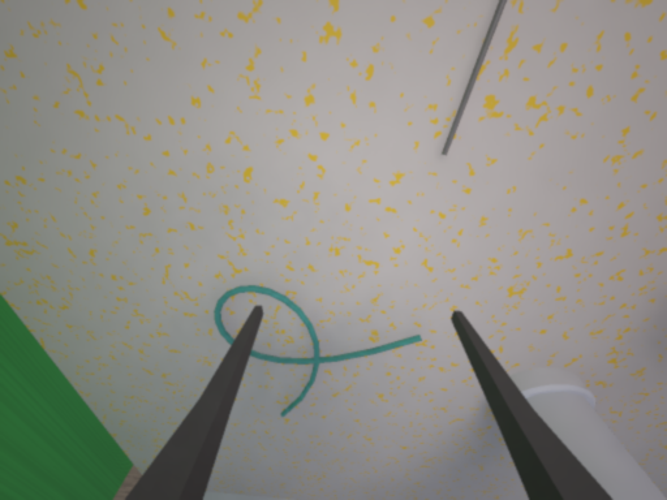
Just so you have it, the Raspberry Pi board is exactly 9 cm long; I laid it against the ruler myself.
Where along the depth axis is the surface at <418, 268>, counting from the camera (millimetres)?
192 mm
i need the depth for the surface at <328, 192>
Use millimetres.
165 mm
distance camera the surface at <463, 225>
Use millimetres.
172 mm
